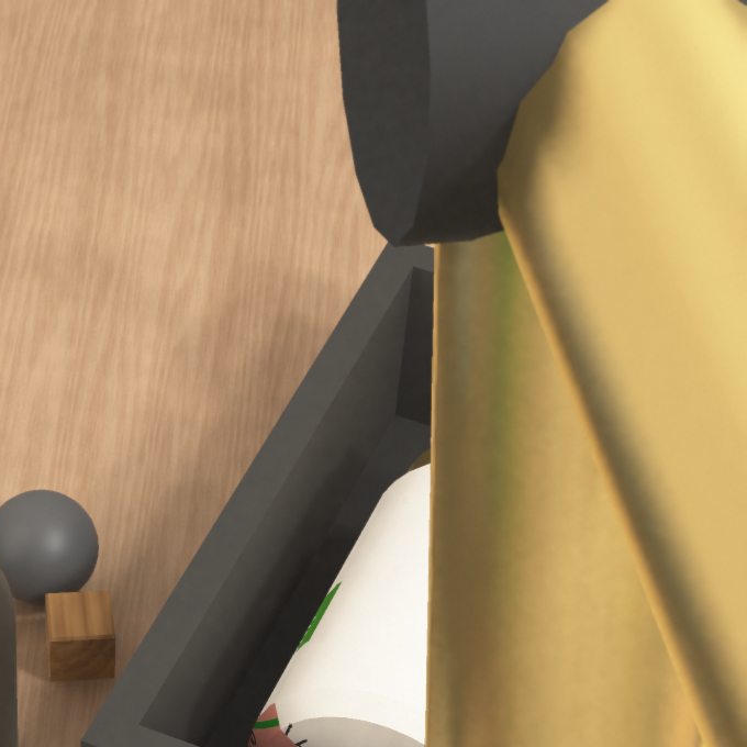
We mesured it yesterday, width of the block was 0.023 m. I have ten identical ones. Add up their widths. 0.23 m
